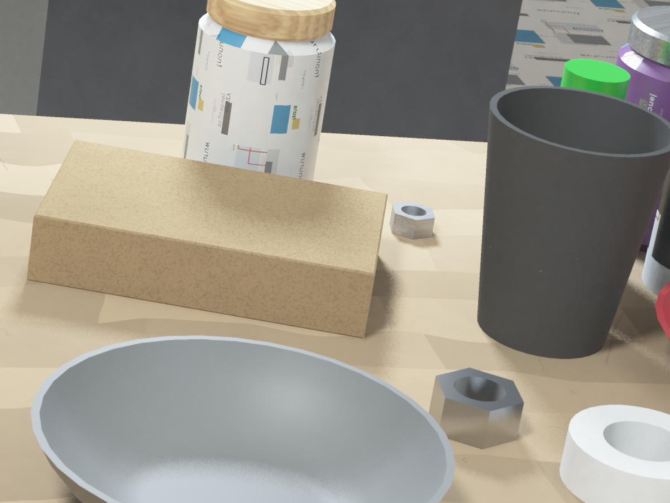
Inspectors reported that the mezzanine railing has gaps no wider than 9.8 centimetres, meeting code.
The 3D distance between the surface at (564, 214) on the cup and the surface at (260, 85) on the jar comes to 16.9 centimetres.
